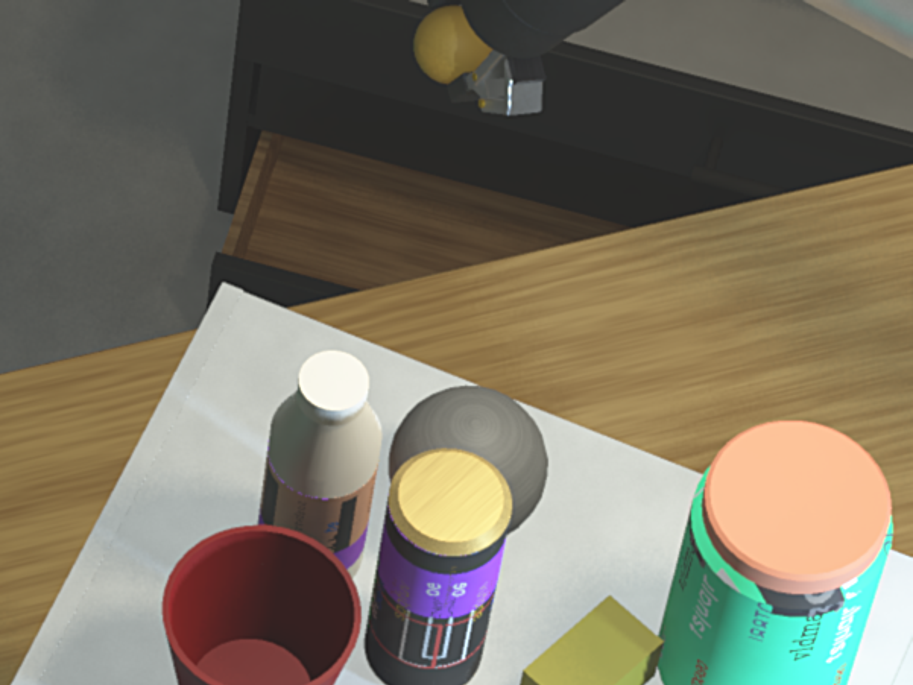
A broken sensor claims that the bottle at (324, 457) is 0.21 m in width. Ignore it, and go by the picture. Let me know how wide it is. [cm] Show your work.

Depth ~ 254.7 cm
Edges: (268, 452), (376, 469)
Apparent size = sqrt((376 - 268)**2 + (469 - 452)**2) = 109 px
Focal length ~ 5870 px
True size = depth * apparent size / focal length = 254.7 * 109 / 5870 = 4.7 cm
